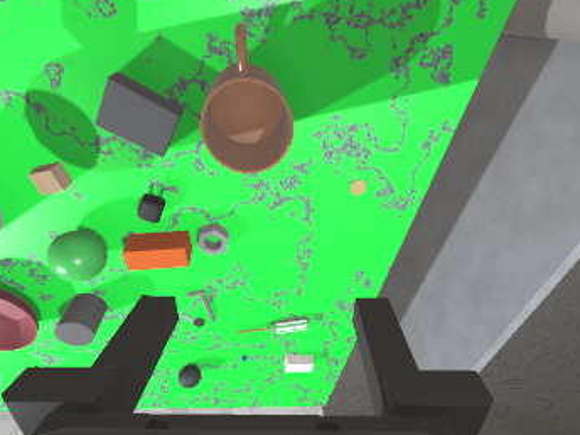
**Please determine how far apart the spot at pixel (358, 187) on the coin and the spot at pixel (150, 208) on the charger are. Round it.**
The vector from the spot at pixel (358, 187) on the coin to the spot at pixel (150, 208) on the charger has a length of 0.27 m.

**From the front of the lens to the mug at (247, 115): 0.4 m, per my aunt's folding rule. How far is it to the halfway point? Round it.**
That comes to 0.2 m.

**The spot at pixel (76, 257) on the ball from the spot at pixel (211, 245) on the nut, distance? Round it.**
The spot at pixel (76, 257) on the ball and the spot at pixel (211, 245) on the nut are 0.17 m apart.

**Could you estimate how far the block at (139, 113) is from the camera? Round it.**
The block at (139, 113) sits 0.36 m from the camera.

